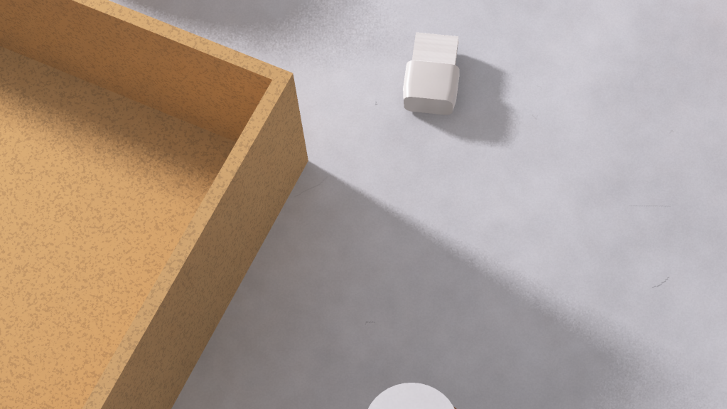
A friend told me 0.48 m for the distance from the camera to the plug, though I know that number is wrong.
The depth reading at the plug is 0.65 m.
